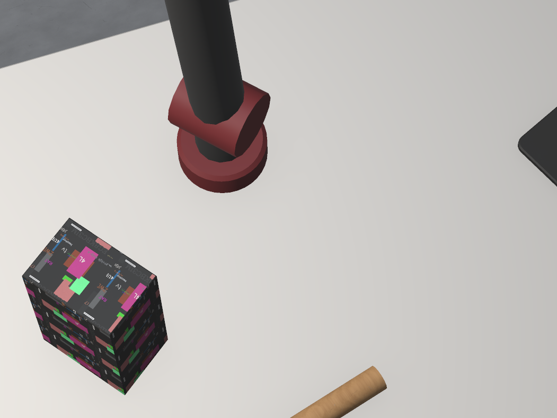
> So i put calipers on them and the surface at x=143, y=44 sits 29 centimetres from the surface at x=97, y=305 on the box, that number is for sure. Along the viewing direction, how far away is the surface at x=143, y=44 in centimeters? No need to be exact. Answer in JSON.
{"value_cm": 154}
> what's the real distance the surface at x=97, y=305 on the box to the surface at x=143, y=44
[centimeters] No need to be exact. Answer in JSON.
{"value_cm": 29}
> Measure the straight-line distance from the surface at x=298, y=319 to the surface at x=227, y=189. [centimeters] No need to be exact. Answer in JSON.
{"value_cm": 11}
